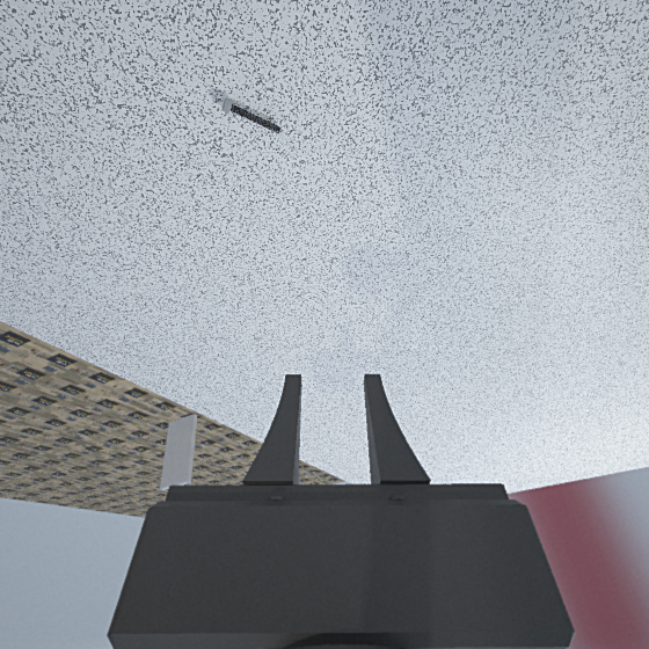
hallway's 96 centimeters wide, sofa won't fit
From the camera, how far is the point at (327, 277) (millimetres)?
313 millimetres
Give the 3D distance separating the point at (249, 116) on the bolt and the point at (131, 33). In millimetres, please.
59 millimetres
